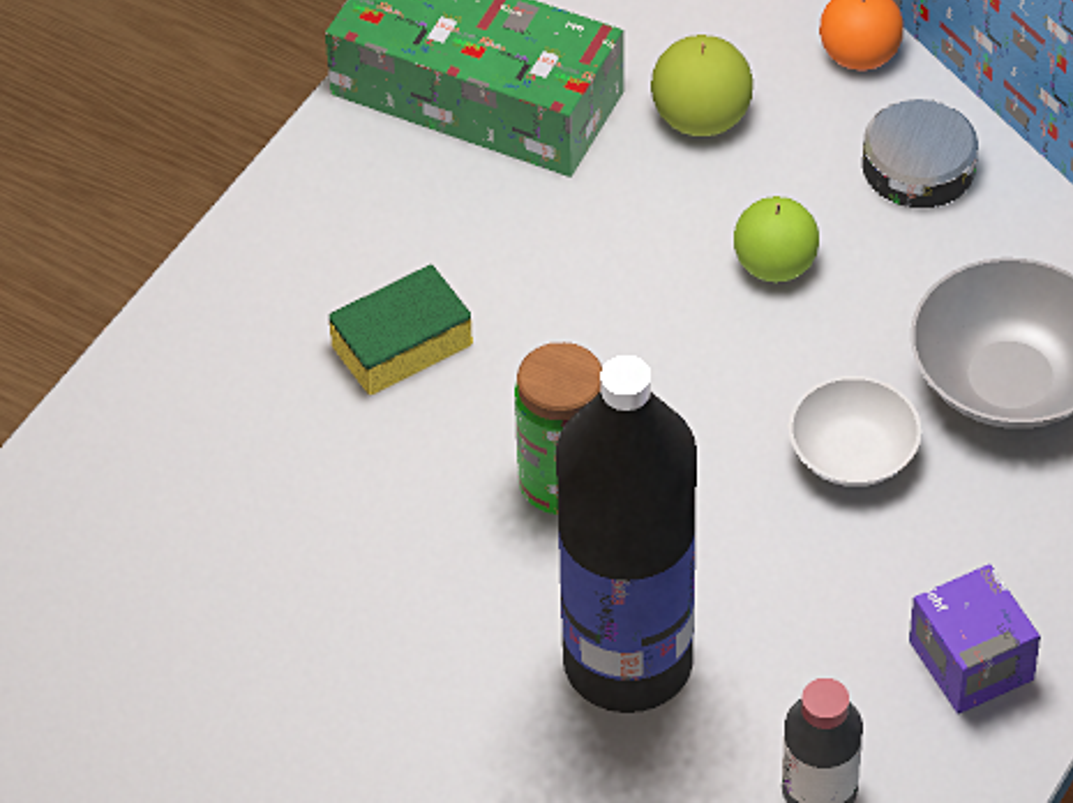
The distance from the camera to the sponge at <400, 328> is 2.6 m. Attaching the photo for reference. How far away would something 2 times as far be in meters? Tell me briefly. It works out to 5.2 m.
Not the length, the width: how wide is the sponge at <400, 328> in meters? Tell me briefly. 0.06 m wide.
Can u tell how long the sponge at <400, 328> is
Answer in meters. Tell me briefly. 0.09 m end to end.
